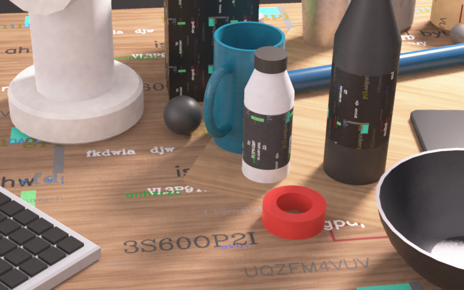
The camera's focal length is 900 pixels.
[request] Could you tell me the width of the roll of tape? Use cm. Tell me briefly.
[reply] For the roll of tape, the width is 5.5 cm.
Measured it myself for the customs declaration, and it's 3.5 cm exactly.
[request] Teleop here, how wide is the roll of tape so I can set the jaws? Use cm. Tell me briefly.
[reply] The span of the roll of tape from edge to edge is 3.5 cm.
